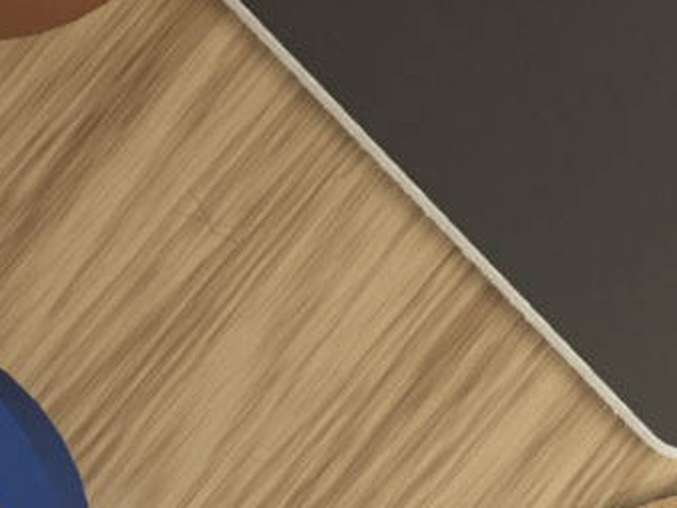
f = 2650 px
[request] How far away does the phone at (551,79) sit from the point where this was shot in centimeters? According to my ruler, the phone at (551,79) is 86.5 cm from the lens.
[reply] 86.5 cm.
